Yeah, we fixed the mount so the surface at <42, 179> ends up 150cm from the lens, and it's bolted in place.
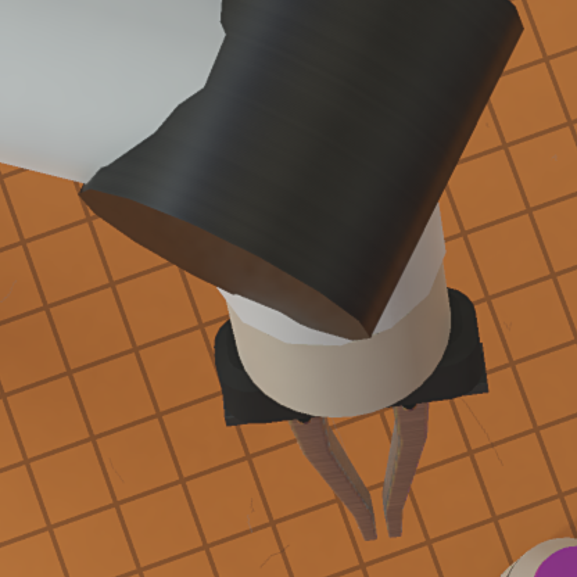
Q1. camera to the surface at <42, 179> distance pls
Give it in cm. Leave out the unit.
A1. 150

